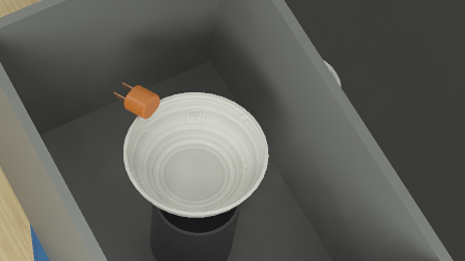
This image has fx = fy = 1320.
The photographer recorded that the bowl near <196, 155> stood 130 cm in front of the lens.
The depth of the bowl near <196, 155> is 130 cm.
